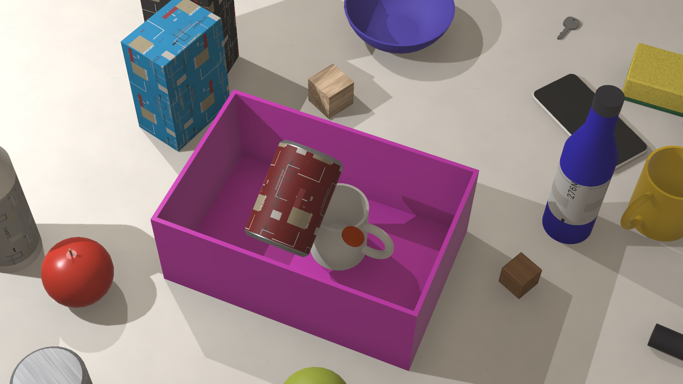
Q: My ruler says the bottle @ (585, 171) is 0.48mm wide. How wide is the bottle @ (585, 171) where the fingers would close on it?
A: It looks closer to 59mm, so I'd double-check that 0.48mm.
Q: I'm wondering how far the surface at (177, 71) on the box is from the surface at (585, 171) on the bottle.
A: approximately 476mm
